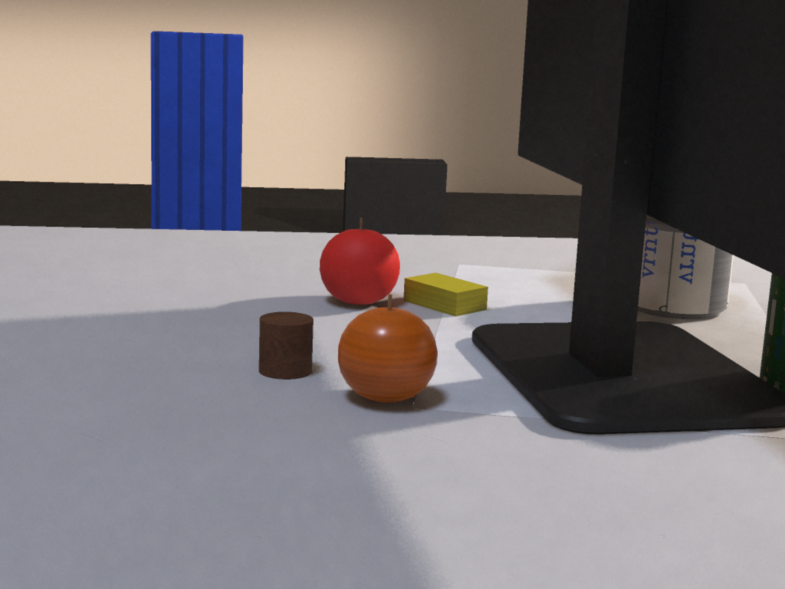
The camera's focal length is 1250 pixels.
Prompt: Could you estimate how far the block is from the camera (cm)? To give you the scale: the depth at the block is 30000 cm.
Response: I think there's been a mix-up: it looks like 101.6 cm, not 30000 cm.

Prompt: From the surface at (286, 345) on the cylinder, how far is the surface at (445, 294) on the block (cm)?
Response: It comes to 22.1 cm.

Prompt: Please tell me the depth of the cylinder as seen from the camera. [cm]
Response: It's 82.9 cm away.

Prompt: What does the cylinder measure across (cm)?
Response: I'd say 3.5 cm.

